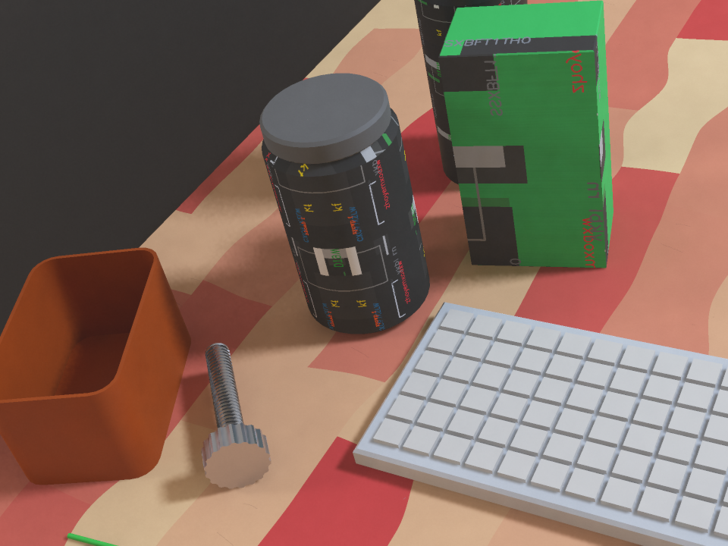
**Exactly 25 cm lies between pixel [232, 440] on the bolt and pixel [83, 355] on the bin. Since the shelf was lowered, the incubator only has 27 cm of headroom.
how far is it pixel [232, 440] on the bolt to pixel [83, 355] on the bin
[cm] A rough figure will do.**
It's 25 cm, as stated.

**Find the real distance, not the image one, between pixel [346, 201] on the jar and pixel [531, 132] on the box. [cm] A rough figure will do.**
Straight line: 17 cm.

